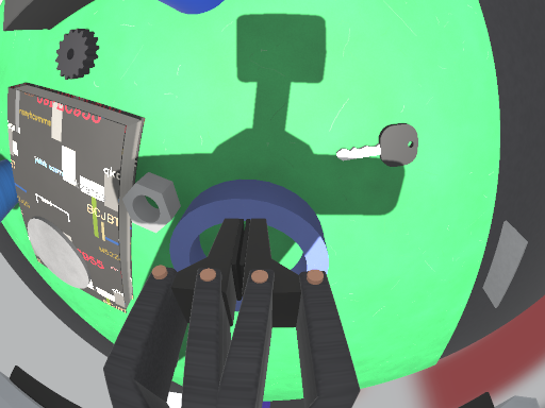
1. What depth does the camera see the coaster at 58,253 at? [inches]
6
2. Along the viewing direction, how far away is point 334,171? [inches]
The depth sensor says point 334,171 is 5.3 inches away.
5.3
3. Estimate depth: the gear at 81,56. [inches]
3.4
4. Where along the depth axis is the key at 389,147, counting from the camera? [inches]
4.8
